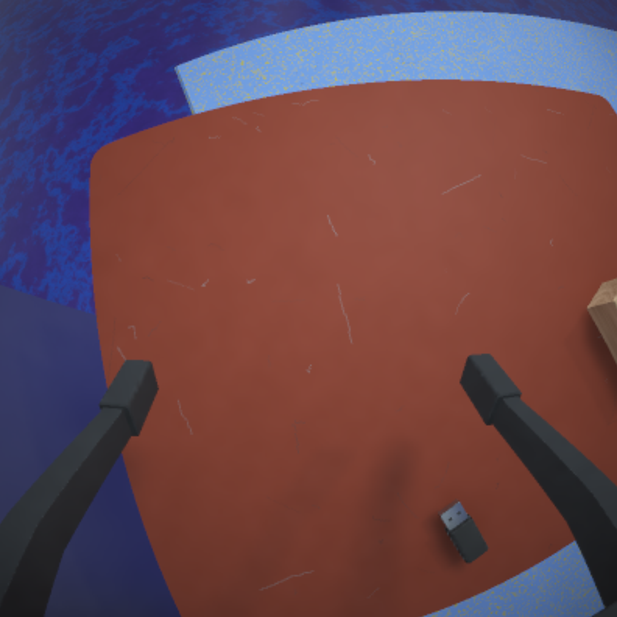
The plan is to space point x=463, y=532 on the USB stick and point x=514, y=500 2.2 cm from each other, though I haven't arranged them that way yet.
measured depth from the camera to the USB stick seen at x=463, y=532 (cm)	13.8
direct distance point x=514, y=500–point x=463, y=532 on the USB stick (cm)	3.9
